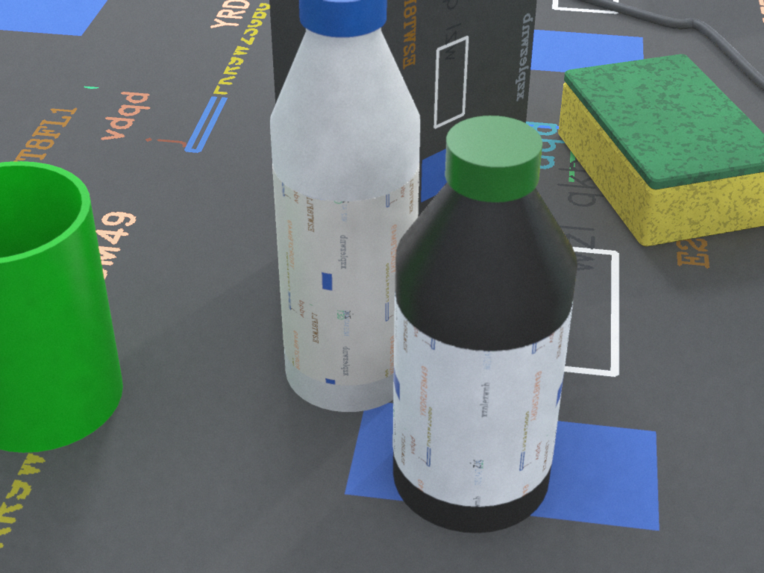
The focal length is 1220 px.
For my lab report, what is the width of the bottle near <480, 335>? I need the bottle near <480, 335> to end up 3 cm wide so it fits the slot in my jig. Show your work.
Depth: about 41.5 cm
Opposite edges: (395, 322), (569, 326)
Apparent size = sqrt((569 - 395)^2 + (326 - 322)^2) = 174 px
True size = depth * apparent size / focal length = 41.5 * 174 / 1220 = 5.9 cm
